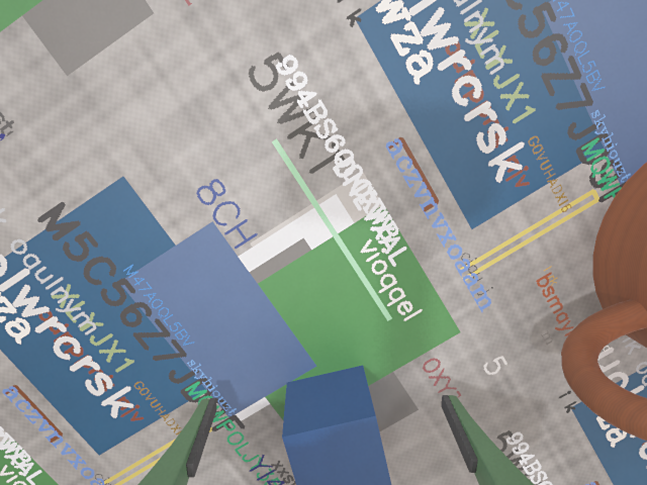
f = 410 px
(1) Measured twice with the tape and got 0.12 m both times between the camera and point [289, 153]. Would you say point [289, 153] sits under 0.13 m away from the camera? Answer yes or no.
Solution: Yes
